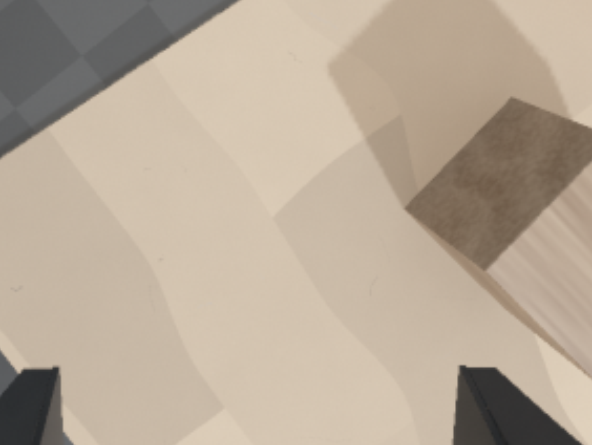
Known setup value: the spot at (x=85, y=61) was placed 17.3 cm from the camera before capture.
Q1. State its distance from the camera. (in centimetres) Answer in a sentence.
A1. The camera is separated from the spot at (x=85, y=61) by 17.3 cm.

